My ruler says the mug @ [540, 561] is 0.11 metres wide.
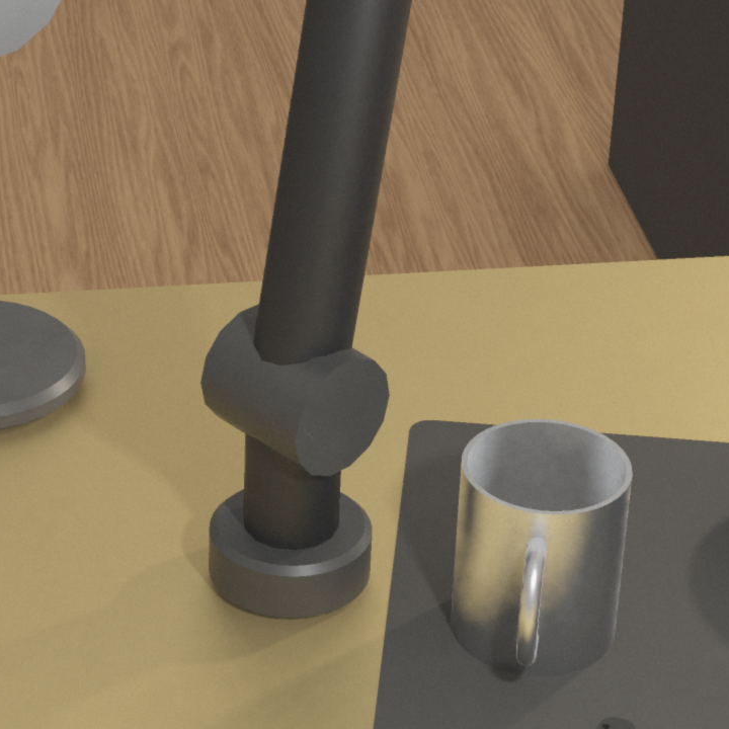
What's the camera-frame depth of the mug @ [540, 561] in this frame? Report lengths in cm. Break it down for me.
True size = 11.0 cm (your figure)
Opposite edges: (455, 541), (623, 553)
Apparent size = √((623 − 455)² + (553 − 541)²) = 168 px
Focal length ≈ 2710 px
Depth = focal length × true size / apparent size = 2710 × 11.0 / 168 = 177.4 cm
